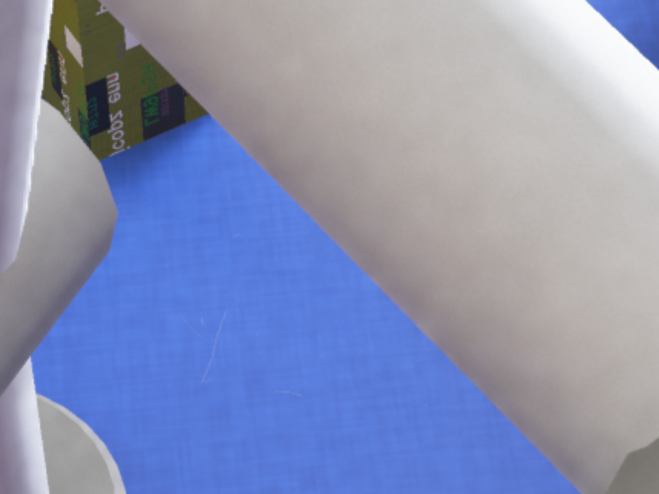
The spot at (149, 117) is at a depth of 44.8 inches.
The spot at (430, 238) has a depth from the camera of 22.3 inches.
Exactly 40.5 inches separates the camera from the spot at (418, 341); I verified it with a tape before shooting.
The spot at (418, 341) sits 40.5 inches from the camera.
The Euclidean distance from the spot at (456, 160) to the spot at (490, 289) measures 1 inch.
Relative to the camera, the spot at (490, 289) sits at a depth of 21 inches.
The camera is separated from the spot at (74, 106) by 42.4 inches.
